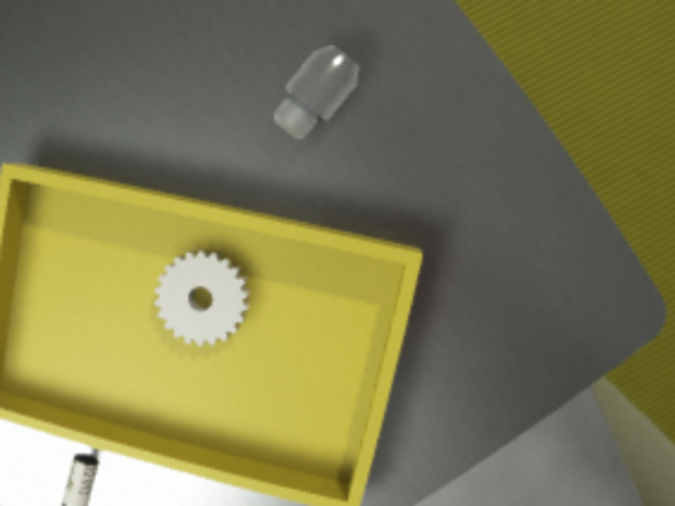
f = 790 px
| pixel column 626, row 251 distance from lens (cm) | 35 |
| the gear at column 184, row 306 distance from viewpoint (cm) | 35.2 |
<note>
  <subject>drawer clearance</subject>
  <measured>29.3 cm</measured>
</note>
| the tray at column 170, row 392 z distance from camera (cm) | 36.6 |
